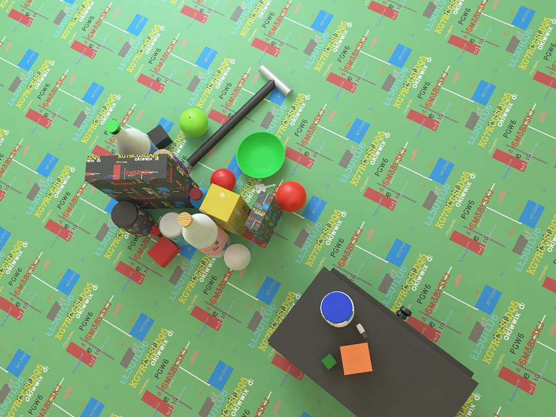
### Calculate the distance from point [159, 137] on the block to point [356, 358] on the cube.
80.9 cm

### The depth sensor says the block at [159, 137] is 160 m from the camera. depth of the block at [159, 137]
Roughly 160.9 cm. The 160 m figure must have the wrong number or unit.

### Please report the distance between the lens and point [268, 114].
163.2 cm

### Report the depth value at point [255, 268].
154 cm

